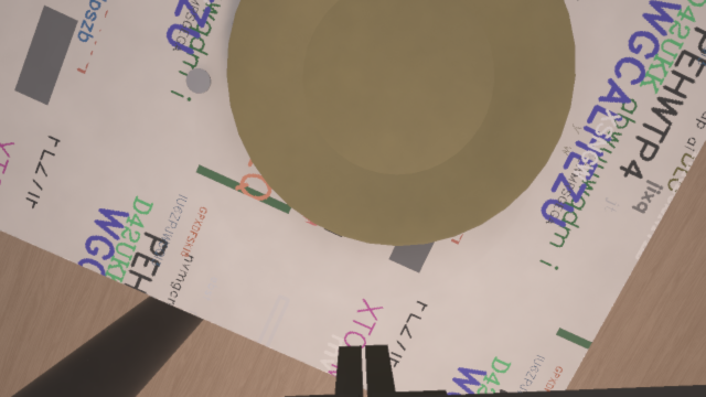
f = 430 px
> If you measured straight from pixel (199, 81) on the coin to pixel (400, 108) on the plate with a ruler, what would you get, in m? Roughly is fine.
Around 0.17 meters, point to point.
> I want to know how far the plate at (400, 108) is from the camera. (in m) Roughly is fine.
Around 0.35 meters.
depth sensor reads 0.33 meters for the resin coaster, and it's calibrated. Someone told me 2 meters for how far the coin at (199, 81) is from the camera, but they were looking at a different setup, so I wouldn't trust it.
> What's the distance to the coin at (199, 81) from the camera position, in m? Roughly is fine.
Depth: 0.35 meters.
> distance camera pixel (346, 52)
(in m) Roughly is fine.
0.34 meters.
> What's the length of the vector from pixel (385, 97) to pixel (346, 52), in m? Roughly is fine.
0.05 meters or so.
